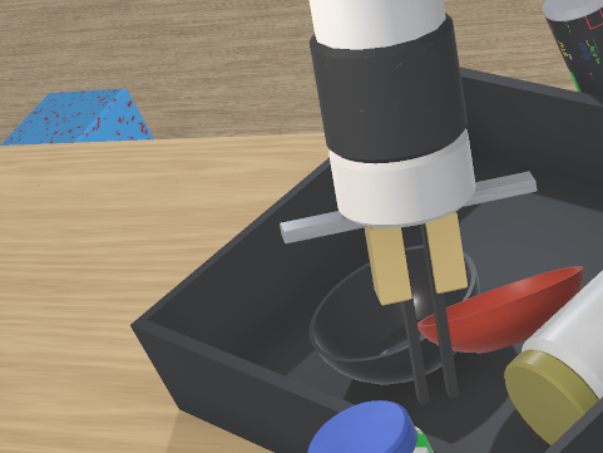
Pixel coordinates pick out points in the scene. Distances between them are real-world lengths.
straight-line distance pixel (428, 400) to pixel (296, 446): 39.4 centimetres
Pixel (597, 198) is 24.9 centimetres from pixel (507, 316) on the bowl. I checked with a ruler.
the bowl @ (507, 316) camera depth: 141.8 centimetres
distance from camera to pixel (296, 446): 153 centimetres
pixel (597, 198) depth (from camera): 164.3 centimetres
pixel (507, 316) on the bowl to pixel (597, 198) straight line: 24.9 centimetres
